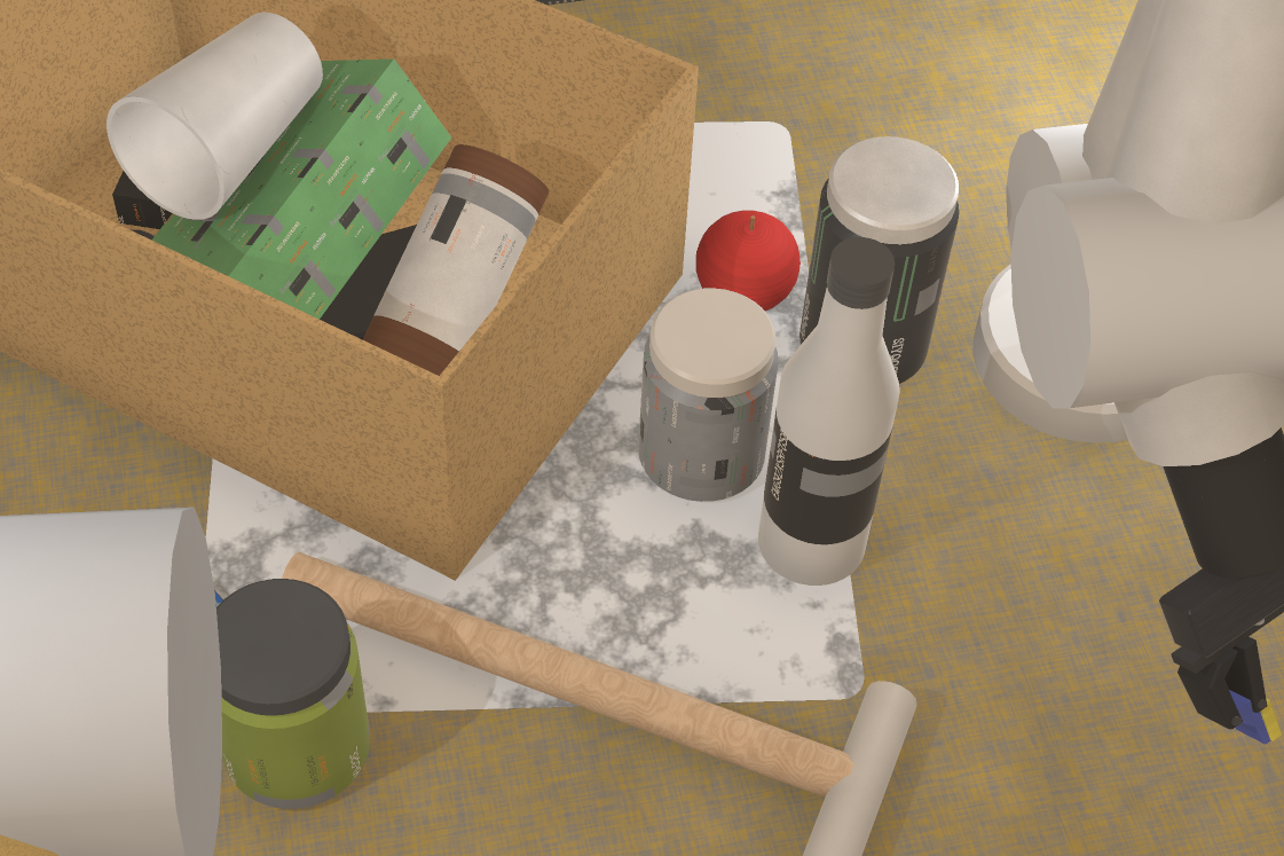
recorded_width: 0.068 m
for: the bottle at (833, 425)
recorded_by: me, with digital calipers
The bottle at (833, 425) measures 0.068 m across.
